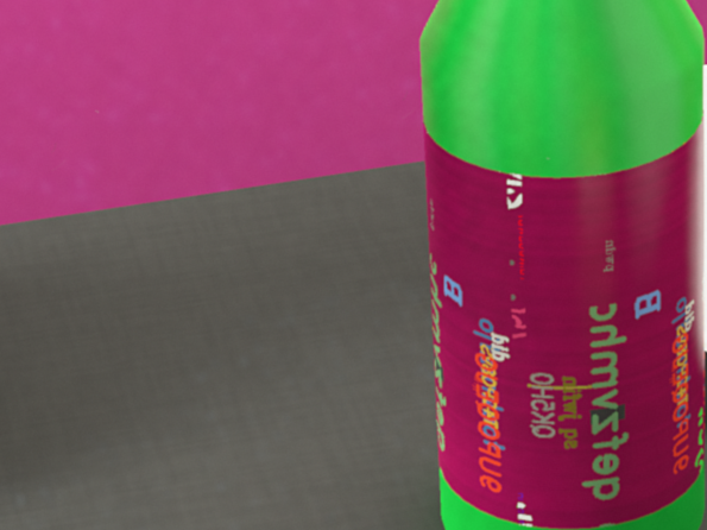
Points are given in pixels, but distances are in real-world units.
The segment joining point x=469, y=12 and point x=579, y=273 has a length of 6.2 centimeters.
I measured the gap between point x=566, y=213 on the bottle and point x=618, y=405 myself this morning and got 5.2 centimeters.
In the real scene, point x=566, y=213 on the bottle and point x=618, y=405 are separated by 5.2 centimeters, point to point.
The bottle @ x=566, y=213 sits 72.9 centimeters from the camera.
